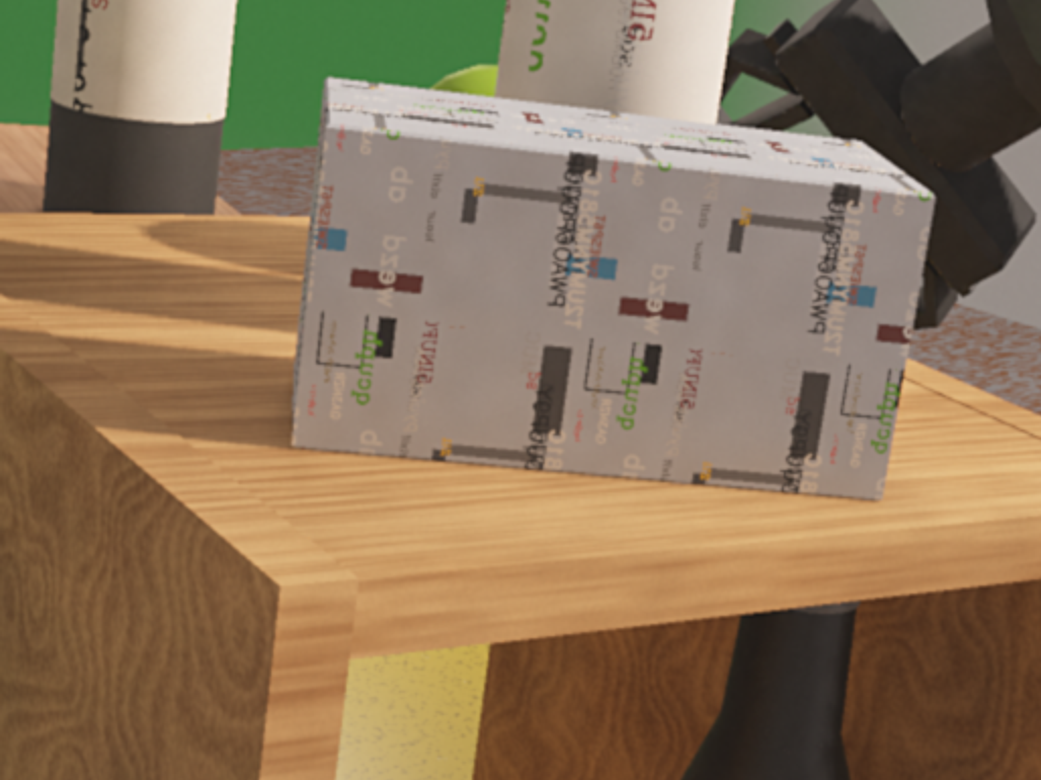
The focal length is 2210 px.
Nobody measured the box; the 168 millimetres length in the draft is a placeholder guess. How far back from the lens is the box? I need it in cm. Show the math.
True size ≈ 13.5 cm
Endpoints: (307, 262), (913, 327)
Apparent size = √((913 - 307)² + (327 - 262)²) = 609 px
Depth = focal length · true size / apparent size = 2210 · 13.5 / 609 = 49.0 cm
